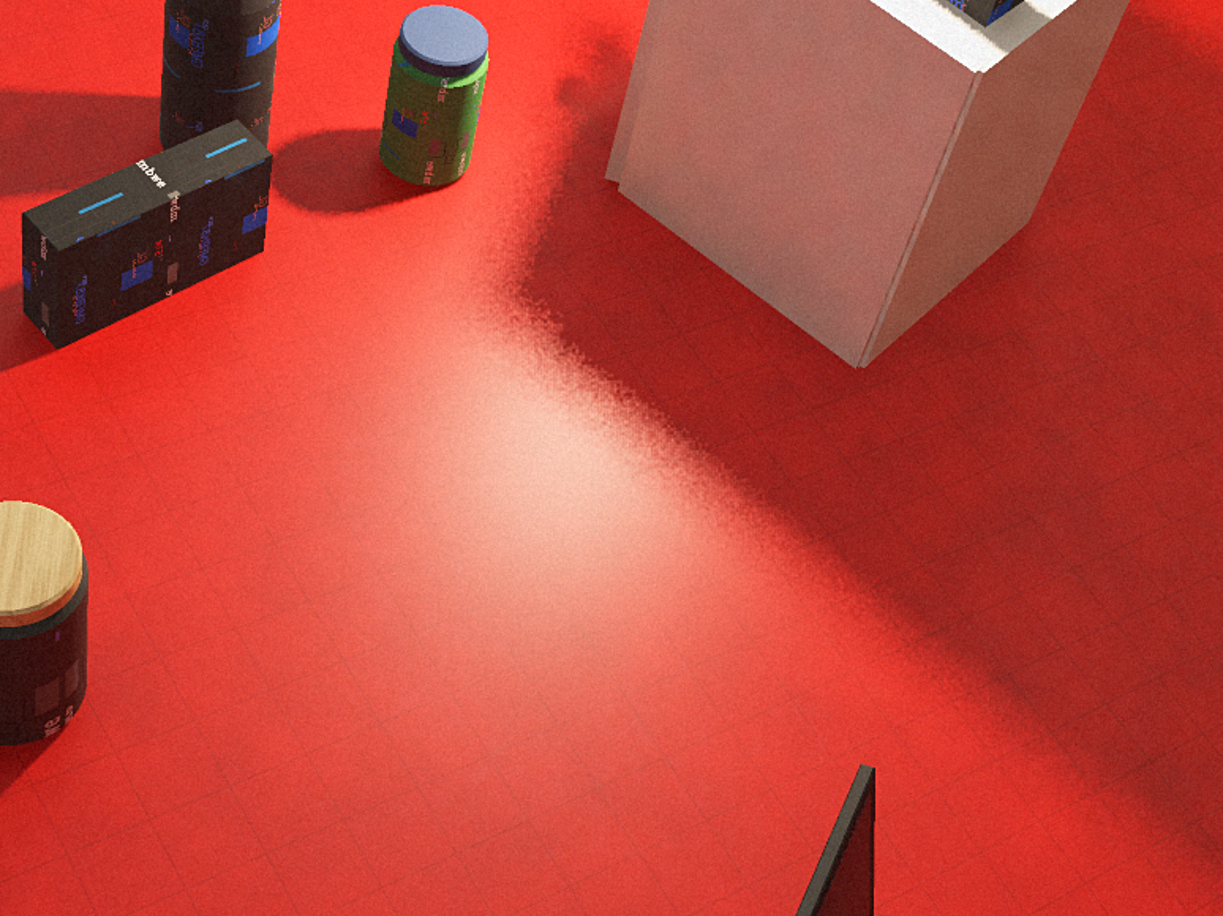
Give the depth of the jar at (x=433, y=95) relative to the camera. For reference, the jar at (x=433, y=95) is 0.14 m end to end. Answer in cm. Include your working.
Real size = 14.0 cm (from the question)
Opposite edges: (419, 184), (449, 6)
Size in pixels = √((449 - 419)² + (184 - 6)²) = 181 px
Focal length ≈ 2250 px
Depth = focal length · real size / size in pixels = 2250 · 14.0 / 181 = 174.0 cm
